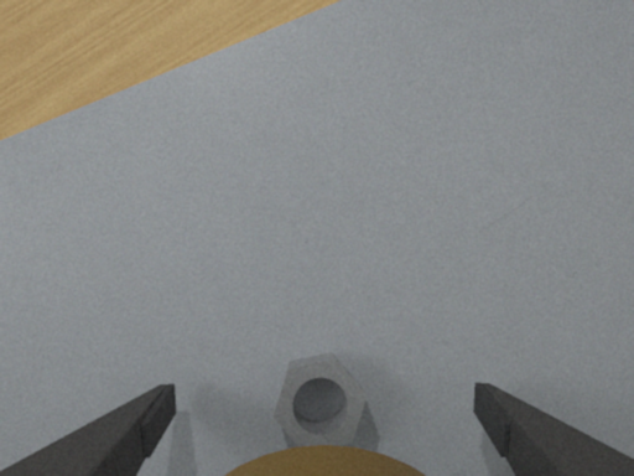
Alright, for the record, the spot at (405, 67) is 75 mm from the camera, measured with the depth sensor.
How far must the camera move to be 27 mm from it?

48 mm

